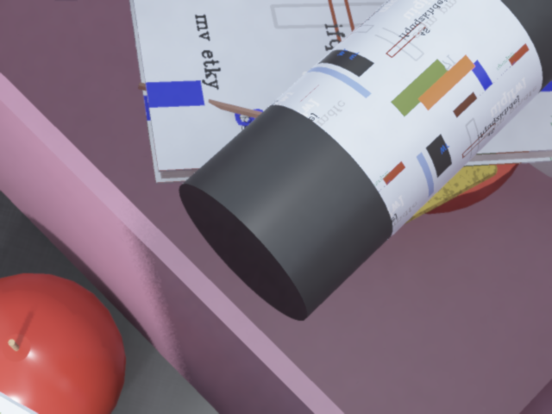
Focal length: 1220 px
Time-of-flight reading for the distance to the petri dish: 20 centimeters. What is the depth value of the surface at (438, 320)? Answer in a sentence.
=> The z-distance from the camera to the surface at (438, 320) is 56.4 centimeters.
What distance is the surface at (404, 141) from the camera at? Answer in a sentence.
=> In camera coordinates, the surface at (404, 141) has a depth of 38.6 centimeters.
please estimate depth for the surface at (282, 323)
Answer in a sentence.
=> The range from the camera to the surface at (282, 323) is 56.3 centimeters.
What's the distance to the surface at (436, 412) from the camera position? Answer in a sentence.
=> The range from the camera to the surface at (436, 412) is 55.1 centimeters.
